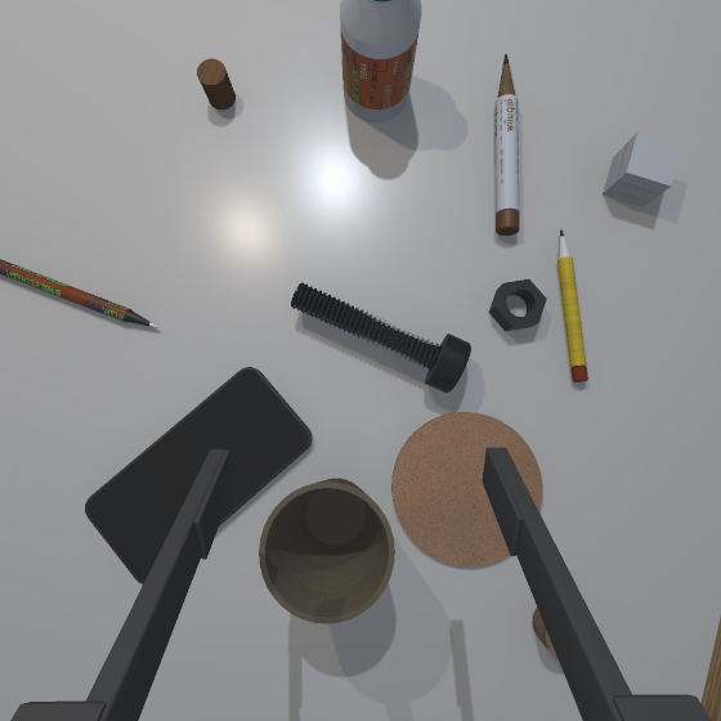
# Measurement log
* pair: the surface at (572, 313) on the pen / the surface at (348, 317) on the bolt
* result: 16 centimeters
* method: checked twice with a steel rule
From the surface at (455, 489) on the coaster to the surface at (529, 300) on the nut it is 14.4 centimeters.
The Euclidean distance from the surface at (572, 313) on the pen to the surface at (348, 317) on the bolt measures 16 centimeters.
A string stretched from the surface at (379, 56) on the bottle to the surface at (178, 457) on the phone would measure 29.4 centimeters.
